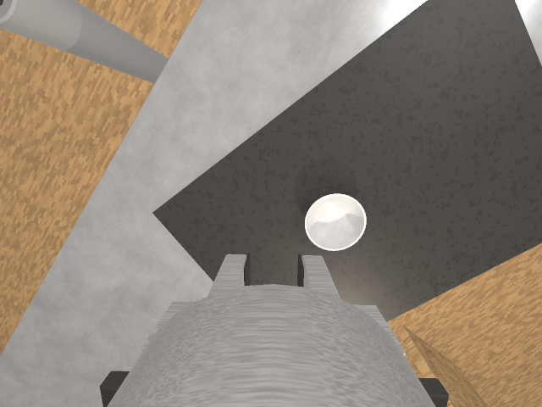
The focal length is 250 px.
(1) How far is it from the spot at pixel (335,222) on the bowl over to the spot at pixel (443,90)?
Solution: approximately 24 centimeters
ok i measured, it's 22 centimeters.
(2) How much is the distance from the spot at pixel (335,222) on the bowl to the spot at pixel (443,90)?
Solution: 22 centimeters
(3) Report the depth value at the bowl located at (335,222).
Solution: approximately 37 centimeters
